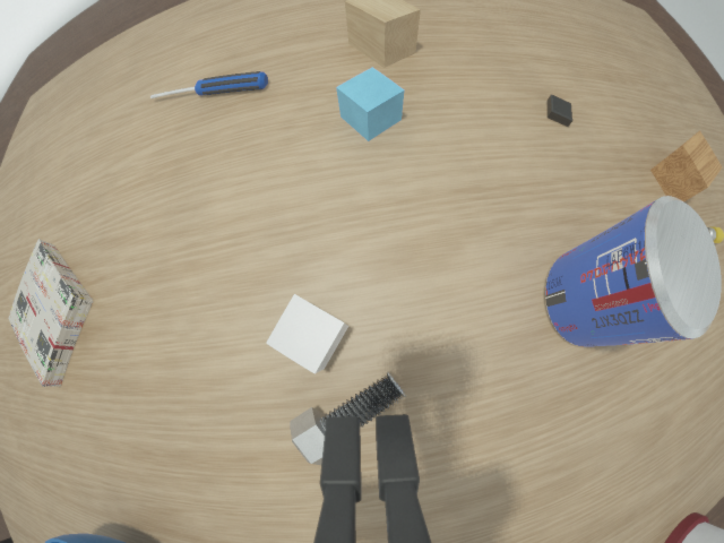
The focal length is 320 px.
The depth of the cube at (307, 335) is 172 mm.
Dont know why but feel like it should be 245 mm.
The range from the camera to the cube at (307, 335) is 172 mm.
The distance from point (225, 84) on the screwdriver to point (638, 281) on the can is 342 mm.
